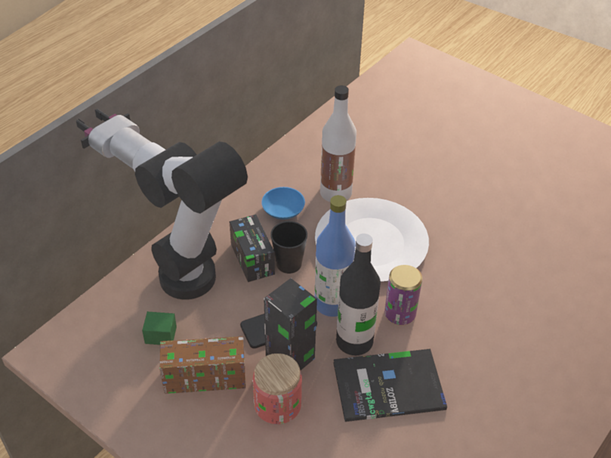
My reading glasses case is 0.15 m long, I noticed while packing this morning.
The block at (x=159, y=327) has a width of 0.06 m.
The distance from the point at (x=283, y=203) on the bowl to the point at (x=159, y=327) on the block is 0.46 m.
